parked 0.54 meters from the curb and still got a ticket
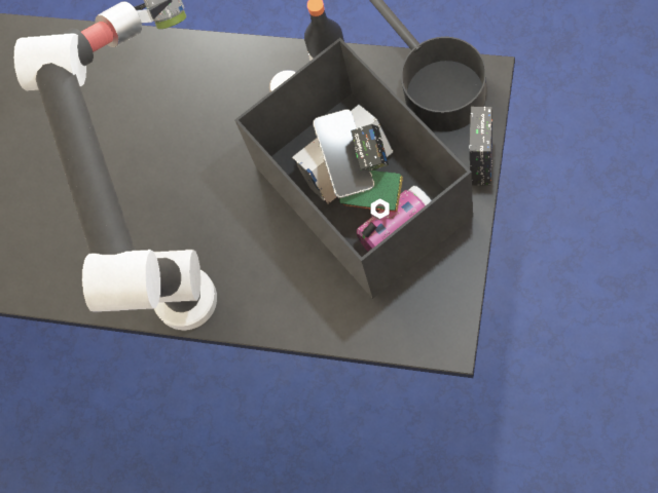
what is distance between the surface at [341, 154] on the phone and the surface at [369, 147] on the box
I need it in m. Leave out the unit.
0.08
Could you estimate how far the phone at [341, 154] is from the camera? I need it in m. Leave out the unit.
2.34
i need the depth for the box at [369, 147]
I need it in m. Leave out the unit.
2.28
